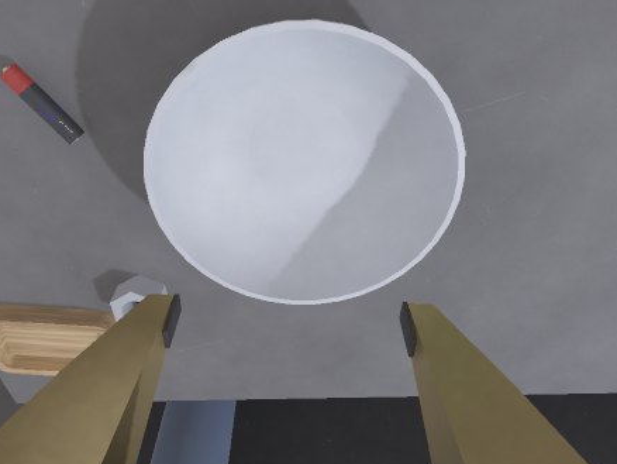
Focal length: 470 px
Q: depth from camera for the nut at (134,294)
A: 11.5 inches.
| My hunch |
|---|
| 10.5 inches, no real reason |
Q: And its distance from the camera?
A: 11.5 inches.
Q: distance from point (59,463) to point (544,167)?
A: 10.4 inches.
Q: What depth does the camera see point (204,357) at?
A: 13.9 inches.
